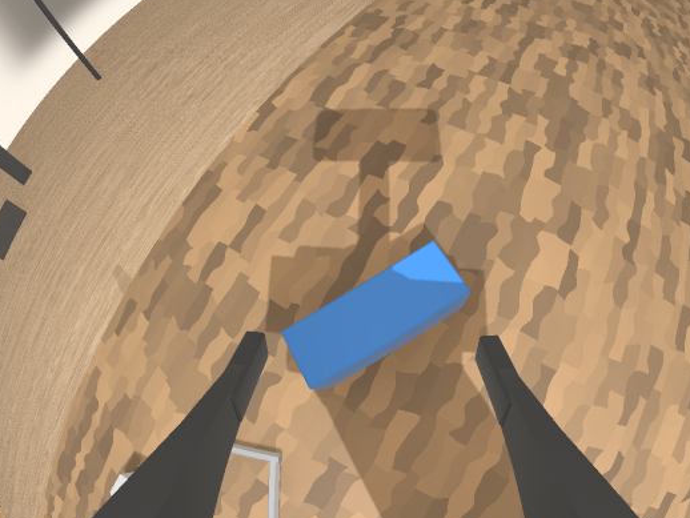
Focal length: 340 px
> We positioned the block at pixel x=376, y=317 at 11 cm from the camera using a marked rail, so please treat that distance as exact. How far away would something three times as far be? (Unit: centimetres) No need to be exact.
It works out to 33 cm.
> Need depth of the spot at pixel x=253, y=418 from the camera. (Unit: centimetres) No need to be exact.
That's 13 cm.
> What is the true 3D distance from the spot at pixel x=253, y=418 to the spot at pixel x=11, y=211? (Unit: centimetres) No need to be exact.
227 cm
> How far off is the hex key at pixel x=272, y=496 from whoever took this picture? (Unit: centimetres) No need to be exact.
Depth: 11 cm.
